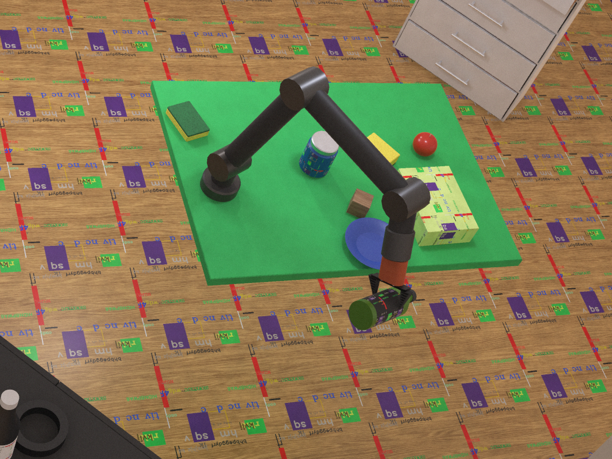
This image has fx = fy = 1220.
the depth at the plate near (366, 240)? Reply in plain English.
Roughly 3.08 m.
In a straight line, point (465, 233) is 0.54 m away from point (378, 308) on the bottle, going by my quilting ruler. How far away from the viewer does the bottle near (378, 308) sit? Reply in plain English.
The depth is 2.71 m.
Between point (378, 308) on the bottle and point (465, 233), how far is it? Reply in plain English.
The answer is 0.54 m.
